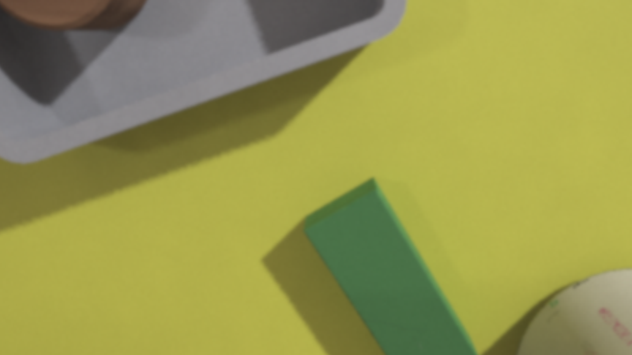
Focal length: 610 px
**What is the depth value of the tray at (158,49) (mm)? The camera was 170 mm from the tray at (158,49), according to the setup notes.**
170

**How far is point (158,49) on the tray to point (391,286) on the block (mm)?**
91

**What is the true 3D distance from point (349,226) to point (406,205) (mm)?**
23

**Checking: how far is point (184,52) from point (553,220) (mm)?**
118

